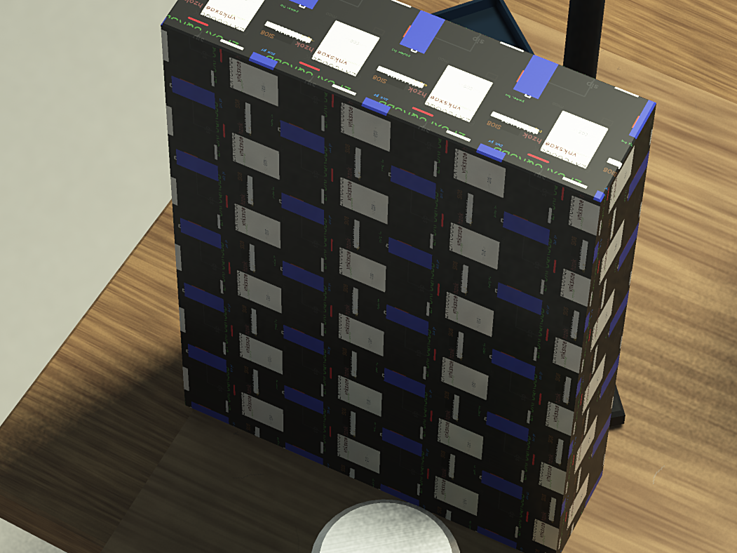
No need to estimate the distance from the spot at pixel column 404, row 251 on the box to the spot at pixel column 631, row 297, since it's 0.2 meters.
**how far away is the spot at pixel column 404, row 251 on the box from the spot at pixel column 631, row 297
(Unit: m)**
0.2 meters

